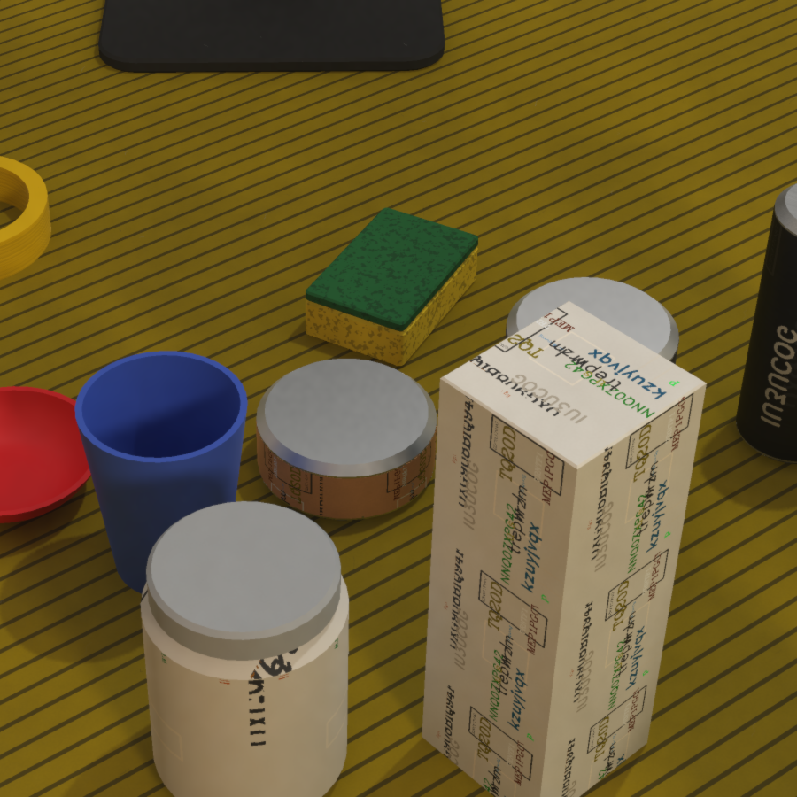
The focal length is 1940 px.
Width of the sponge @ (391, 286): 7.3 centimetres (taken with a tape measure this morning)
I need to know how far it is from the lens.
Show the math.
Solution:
True size = 7.3 cm (as stated)
Endpoints: (347, 247), (437, 323)
Size in the image = √((437 - 347)² + (323 - 247)²) = 118 px
Distance = focal length · true size / size in the image = 1940 · 7.3 / 118 = 120.0 cm
